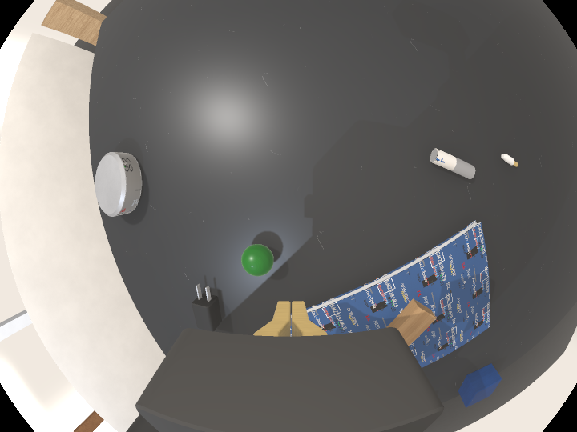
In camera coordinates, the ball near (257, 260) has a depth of 17.5 cm.
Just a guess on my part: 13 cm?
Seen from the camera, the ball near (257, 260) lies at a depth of 17.5 cm.
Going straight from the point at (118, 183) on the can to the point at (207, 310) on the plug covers 18.2 cm.
